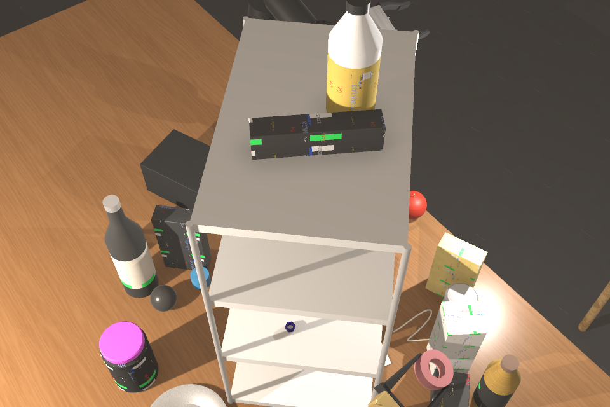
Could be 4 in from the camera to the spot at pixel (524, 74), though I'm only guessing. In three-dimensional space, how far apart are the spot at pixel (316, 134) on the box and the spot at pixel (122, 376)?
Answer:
27 in
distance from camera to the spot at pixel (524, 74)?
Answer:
Roughly 123 in from the viewpoint.
